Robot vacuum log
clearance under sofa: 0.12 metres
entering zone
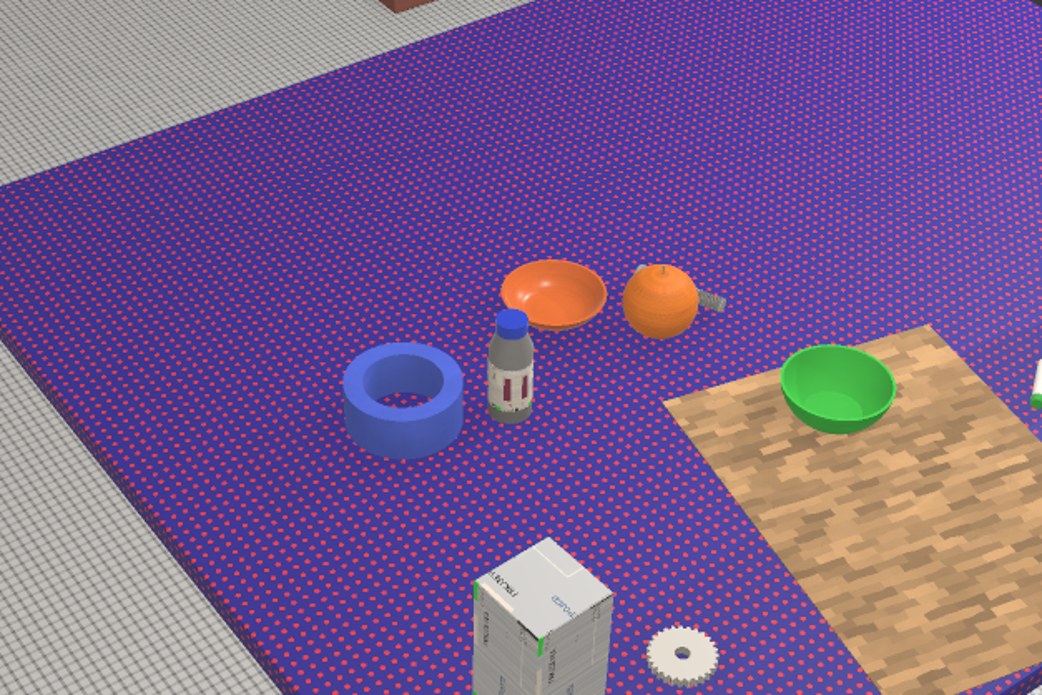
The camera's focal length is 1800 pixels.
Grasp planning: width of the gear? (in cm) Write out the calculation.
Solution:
Distance from the camera ≈ 149.2 cm
Edge pixels: (646, 650), (716, 664)
Apparent size = √((716 - 646)² + (664 - 650)²) = 71 px
Real size = distance from the camera × apparent size / focal length = 149.2 × 71 / 1800 = 5.9 cm
